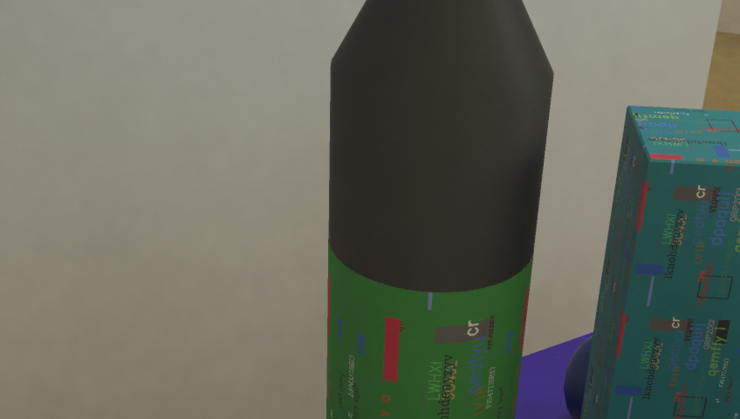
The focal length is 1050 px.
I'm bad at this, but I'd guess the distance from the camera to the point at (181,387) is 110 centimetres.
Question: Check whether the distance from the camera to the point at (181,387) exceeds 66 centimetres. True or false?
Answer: true

